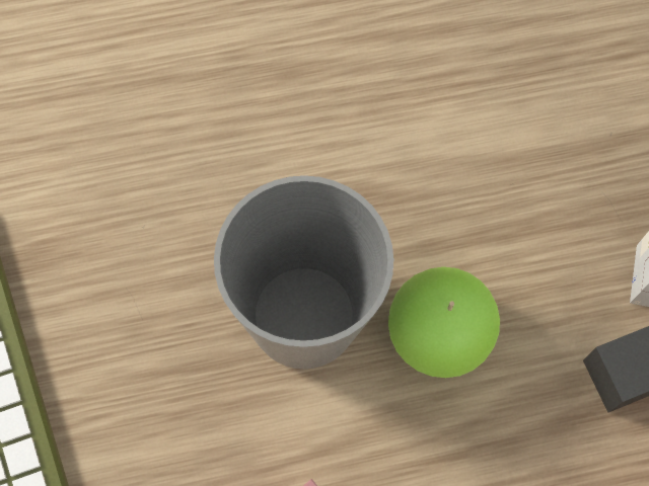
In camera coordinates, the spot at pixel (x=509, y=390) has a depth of 0.67 m.
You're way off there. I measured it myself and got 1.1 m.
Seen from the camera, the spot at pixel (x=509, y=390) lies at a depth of 1.1 m.
